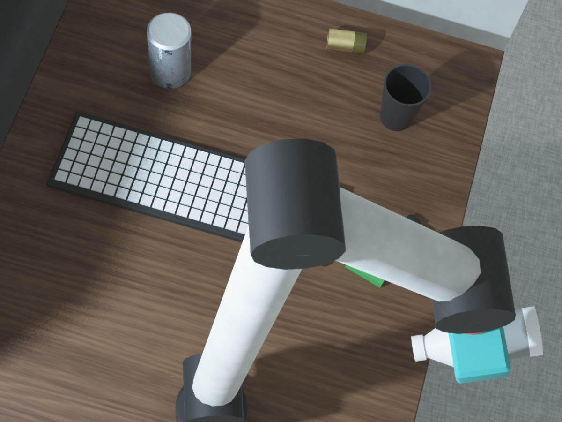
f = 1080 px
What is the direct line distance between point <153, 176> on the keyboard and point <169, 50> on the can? roughly 190 millimetres
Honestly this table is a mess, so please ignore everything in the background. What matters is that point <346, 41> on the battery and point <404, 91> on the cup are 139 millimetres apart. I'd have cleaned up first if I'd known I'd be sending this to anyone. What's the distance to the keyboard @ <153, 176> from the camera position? roughly 1756 millimetres
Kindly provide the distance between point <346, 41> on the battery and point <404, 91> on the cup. 139 millimetres
